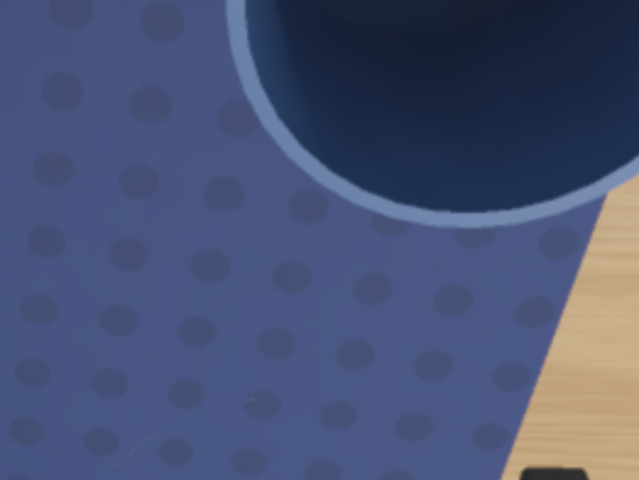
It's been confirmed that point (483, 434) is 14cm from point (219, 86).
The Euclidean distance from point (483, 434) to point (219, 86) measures 14cm.
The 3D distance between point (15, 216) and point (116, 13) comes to 6.7cm.
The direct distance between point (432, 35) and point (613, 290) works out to 9.8cm.
